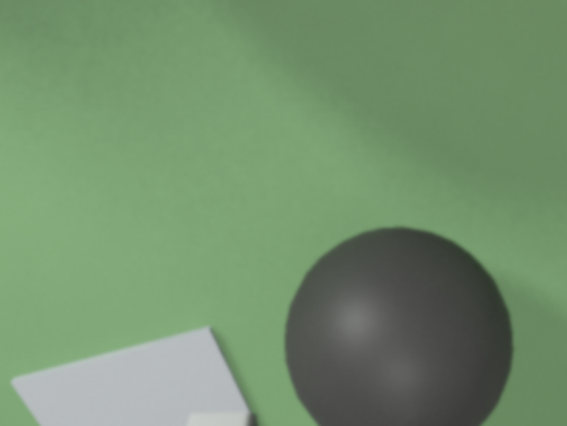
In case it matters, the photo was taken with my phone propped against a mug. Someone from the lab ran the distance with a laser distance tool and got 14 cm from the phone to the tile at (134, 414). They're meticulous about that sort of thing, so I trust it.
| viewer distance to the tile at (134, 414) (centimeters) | 14 |
